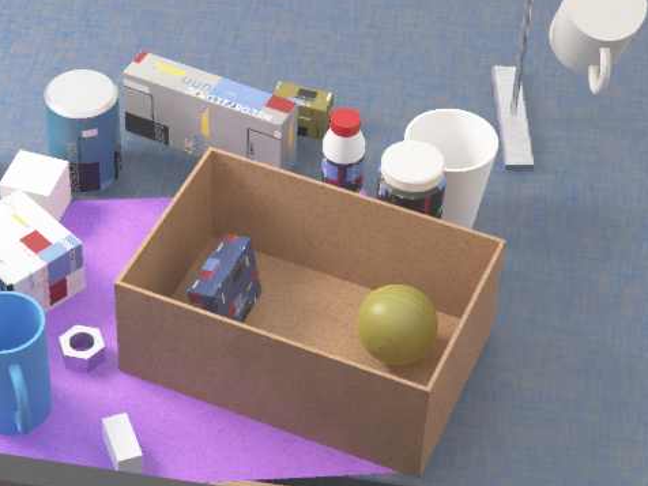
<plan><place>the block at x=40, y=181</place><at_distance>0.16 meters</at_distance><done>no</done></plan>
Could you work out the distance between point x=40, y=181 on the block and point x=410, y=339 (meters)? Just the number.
0.41
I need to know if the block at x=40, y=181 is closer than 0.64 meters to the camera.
no
